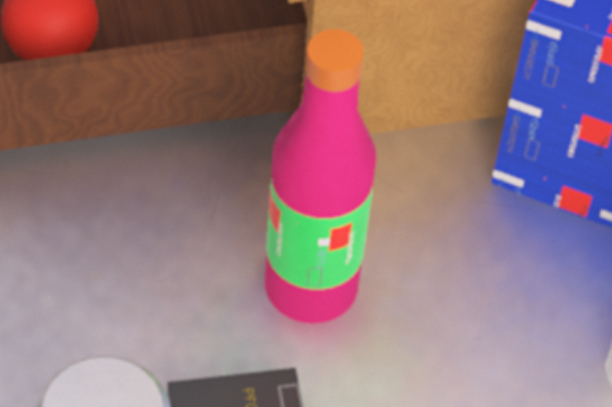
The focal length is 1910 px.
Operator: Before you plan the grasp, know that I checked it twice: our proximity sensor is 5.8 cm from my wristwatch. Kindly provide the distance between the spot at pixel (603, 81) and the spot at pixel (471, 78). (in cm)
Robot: Roughly 13.2 cm
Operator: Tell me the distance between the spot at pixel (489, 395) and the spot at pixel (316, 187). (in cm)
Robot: Roughly 18.9 cm
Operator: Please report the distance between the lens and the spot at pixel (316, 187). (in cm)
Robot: Roughly 109.1 cm
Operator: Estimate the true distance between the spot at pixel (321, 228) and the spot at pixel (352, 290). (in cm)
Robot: Roughly 9 cm
